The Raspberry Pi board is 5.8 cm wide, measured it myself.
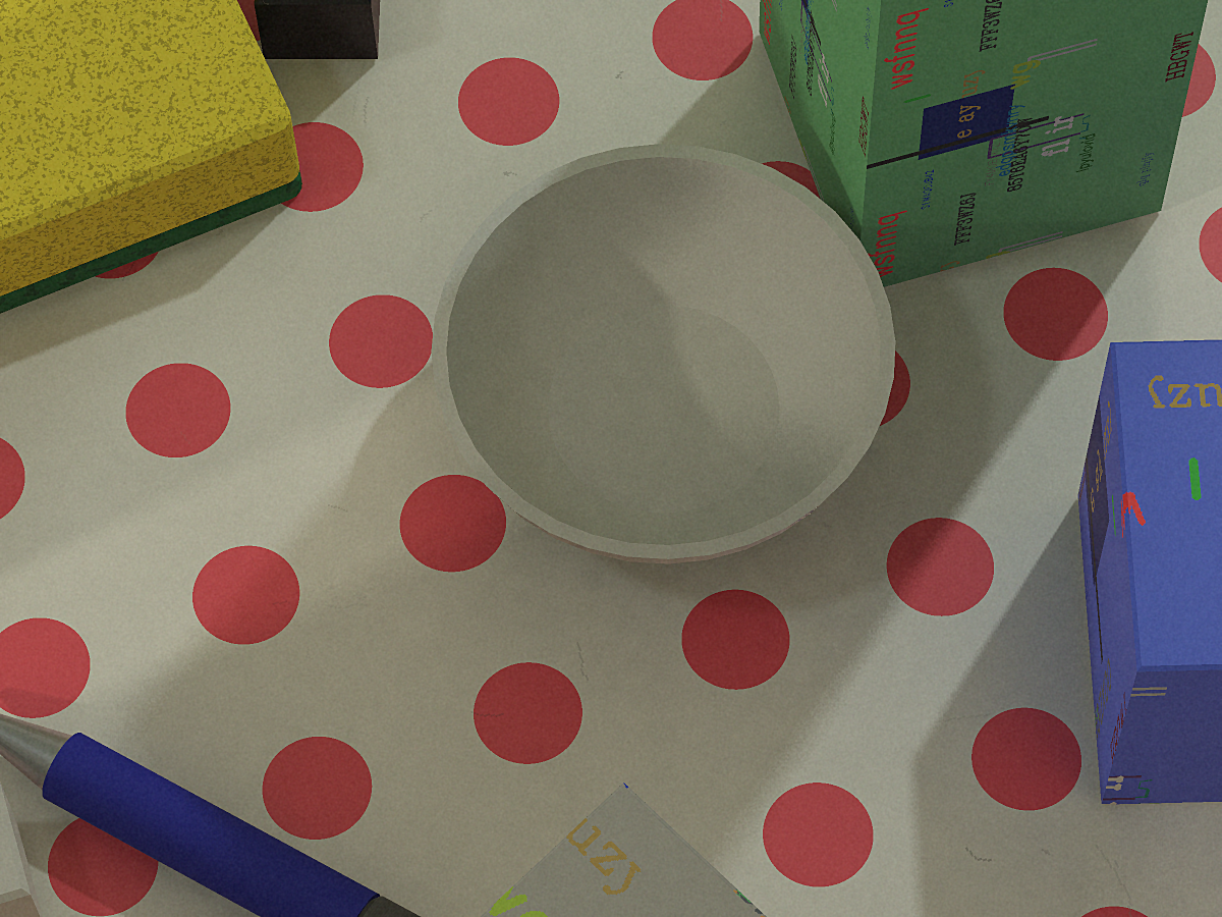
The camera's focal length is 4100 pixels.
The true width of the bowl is 9.2 cm.
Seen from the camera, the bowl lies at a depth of 84.7 cm.
